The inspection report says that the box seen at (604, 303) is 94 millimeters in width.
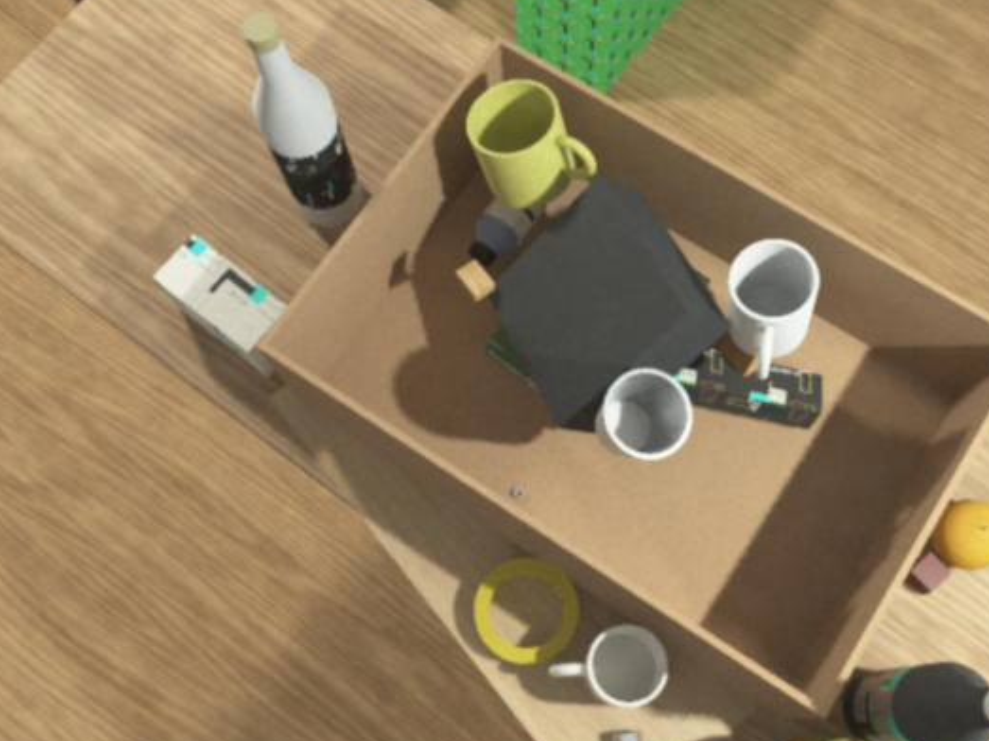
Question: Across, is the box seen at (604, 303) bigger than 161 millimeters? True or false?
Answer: False.

